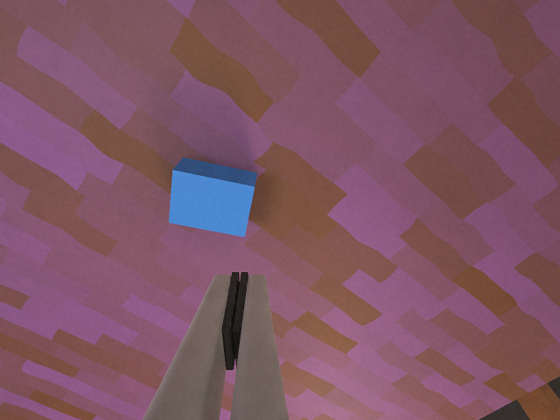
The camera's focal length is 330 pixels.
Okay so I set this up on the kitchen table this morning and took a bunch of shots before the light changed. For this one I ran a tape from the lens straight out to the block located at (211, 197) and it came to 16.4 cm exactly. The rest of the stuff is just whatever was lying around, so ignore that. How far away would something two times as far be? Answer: It works out to 32.8 cm.
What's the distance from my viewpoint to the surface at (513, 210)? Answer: The z-distance from the camera to the surface at (513, 210) is 18.7 cm.
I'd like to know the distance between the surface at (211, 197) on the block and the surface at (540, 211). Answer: A straight line from the surface at (211, 197) on the block to the surface at (540, 211) would be 18.3 cm long.
